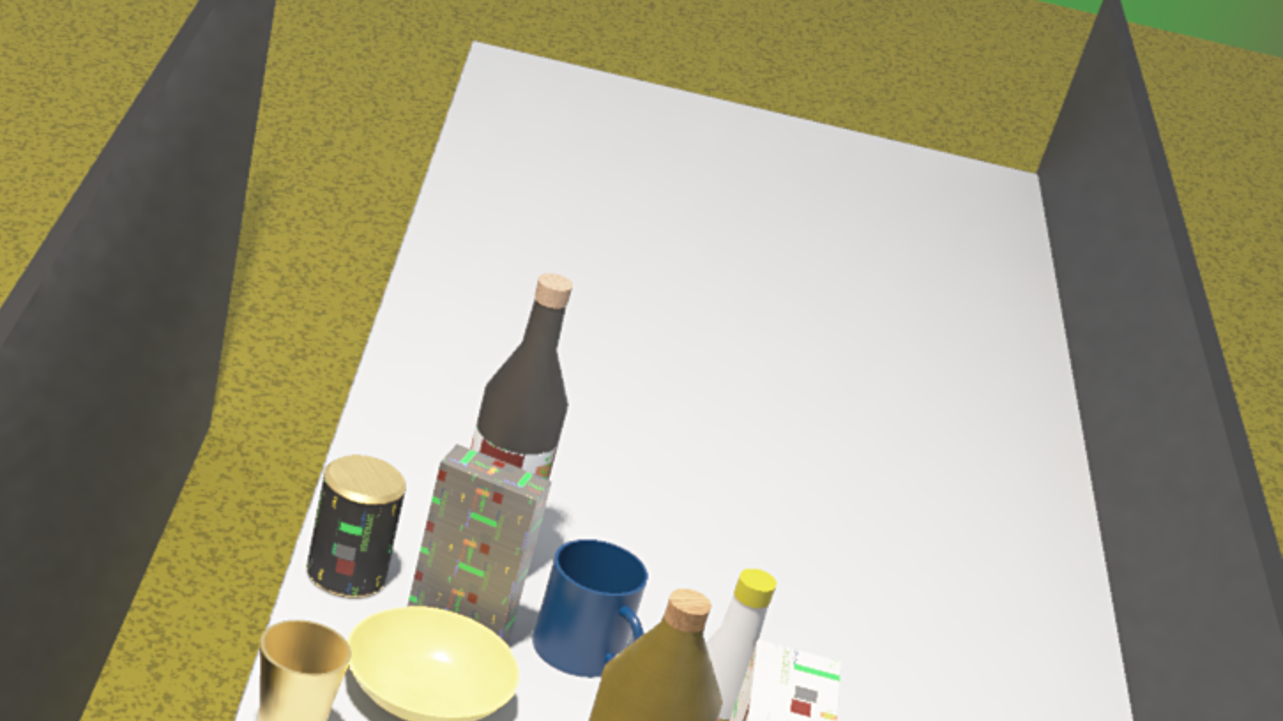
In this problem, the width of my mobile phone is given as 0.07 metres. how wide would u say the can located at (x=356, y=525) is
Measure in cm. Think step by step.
Distance from the camera ≈ 199.5 cm
Edges: (314, 518), (394, 533)
Apparent size = sqrt((394 - 314)^2 + (533 - 518)^2) = 81 px
Focal length ≈ 2270 px
Physical size = distance from the camera * apparent size / focal length = 199.5 * 81 / 2270 = 7.1 cm
